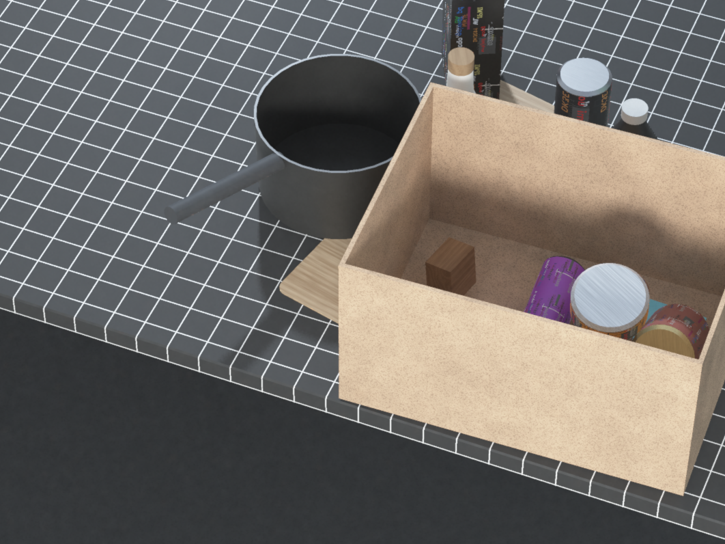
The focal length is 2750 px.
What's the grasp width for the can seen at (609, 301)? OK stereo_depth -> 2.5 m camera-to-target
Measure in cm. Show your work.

Depth ~ 250.0 cm (as stated)
Edge pixels: (572, 288), (648, 309)
Apparent size = sqrt((648 - 572)**2 + (309 - 288)**2) = 79 px
Real size = depth * apparent size / focal length = 250.0 * 79 / 2750 = 7.2 cm
